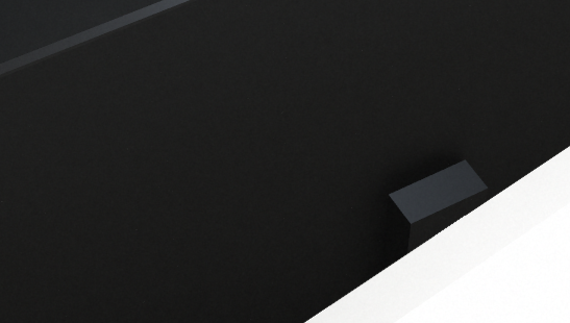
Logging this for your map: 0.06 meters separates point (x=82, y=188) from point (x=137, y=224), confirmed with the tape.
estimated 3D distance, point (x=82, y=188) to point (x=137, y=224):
0.06 meters
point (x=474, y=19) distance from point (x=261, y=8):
0.17 meters
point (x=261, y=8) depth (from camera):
0.89 meters
